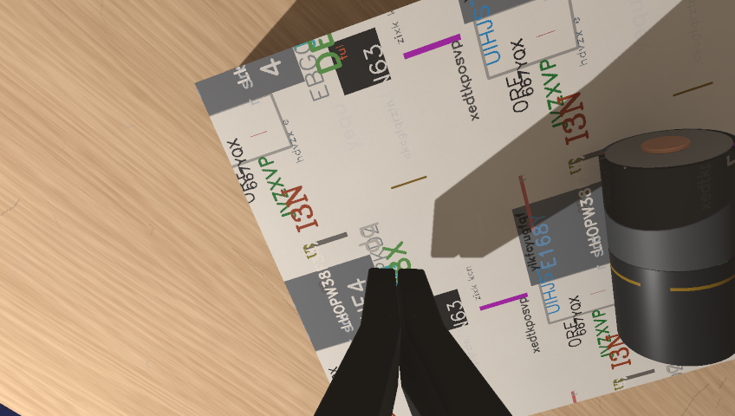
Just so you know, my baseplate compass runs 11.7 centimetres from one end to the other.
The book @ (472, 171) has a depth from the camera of 15.1 centimetres.
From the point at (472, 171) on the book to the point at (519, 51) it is 3.7 centimetres.
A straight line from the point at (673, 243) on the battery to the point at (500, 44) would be 7 centimetres long.
